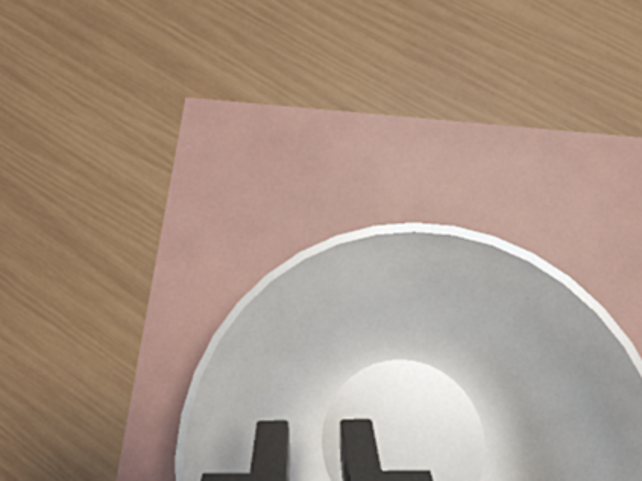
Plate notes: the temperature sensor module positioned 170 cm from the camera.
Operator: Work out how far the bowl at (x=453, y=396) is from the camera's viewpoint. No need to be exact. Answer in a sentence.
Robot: The camera is 23 cm from the bowl at (x=453, y=396).
